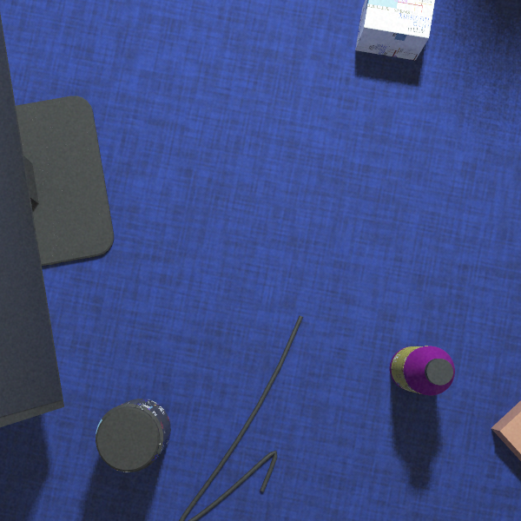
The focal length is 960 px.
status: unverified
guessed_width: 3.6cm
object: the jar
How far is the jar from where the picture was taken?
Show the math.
Physical span ≈ 7.7 cm
Opposite edges: (109, 410), (156, 458)
Span in pixels = √((156 − 109)² + (458 − 410)²) = 67 px
Depth = focal length × physical span ÷ span in pixels = 960 × 7.7 ÷ 67 = 110.3 cm
